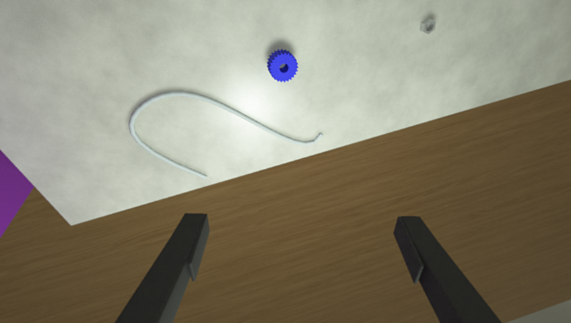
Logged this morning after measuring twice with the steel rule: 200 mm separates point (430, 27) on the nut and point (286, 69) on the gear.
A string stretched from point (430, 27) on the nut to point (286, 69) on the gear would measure 200 mm.
